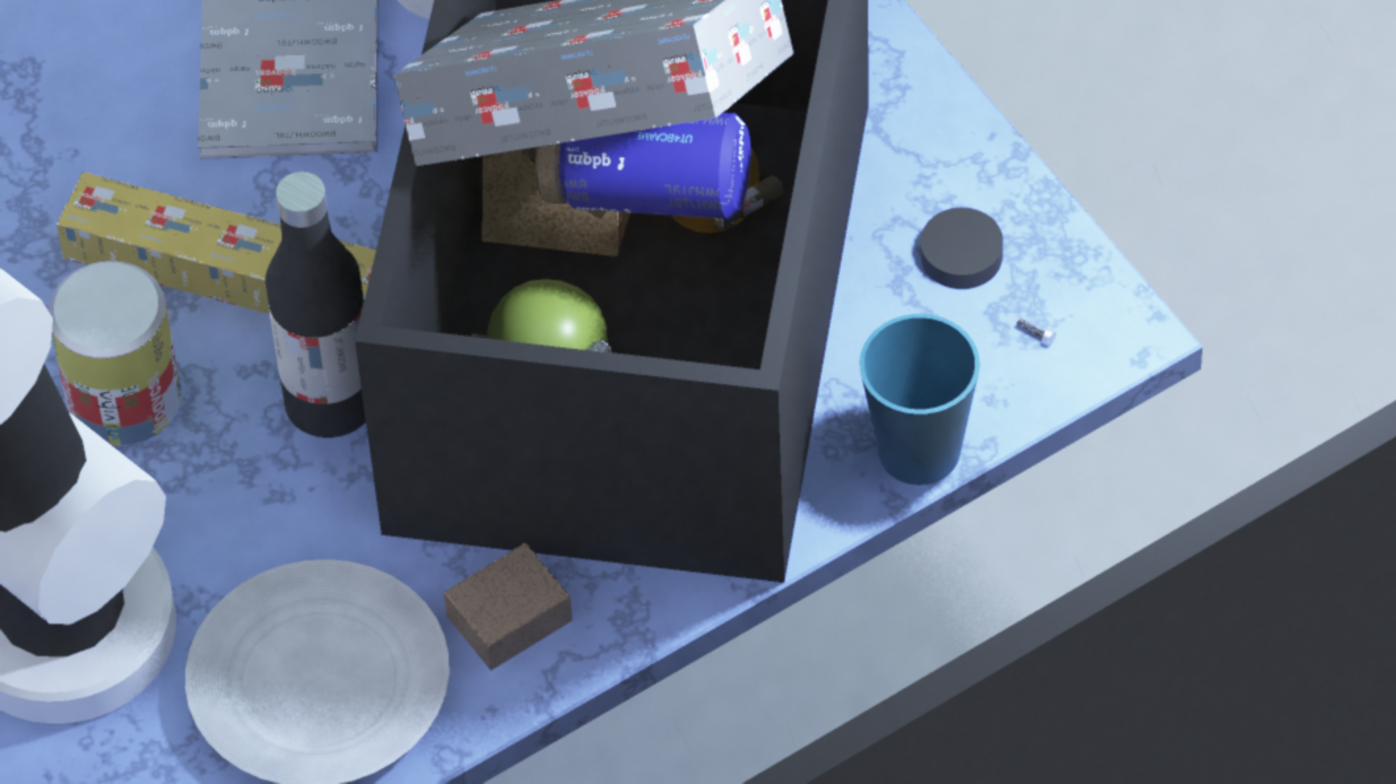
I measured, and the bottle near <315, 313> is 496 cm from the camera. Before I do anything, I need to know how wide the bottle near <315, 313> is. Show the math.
Depth = 496.0 cm, as given
Endpoints: (271, 311), (363, 297)
Size in the image = sqrt((363 - 271)^2 + (311 - 297)^2) = 93 px
Focal length: about 5930 px
True size = depth * size in the image / focal length = 496.0 * 93 / 5930 = 7.8 cm
